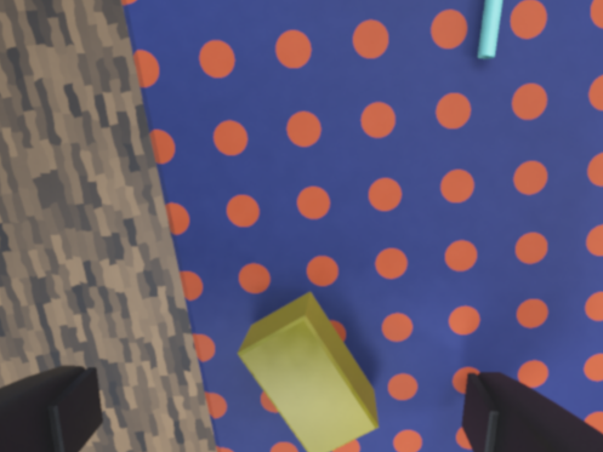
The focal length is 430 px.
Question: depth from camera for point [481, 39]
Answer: 93 millimetres

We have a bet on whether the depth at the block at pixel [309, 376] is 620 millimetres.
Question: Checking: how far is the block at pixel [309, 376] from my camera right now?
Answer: 96 millimetres

